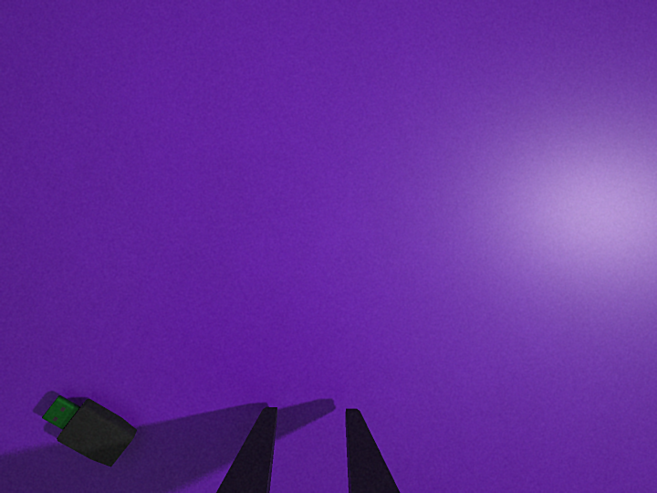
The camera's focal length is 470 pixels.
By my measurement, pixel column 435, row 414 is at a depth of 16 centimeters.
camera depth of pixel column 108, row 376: 14 centimeters.
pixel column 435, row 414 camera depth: 16 centimeters.
